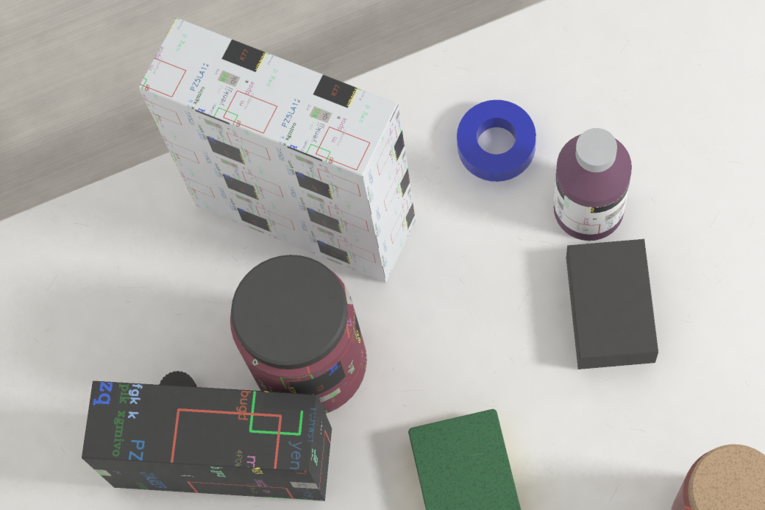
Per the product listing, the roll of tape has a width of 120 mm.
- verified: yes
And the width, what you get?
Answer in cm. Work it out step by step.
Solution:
True size ≈ 12.0 cm (your figure)
No estimate is needed, so the answer is 12.0 cm.
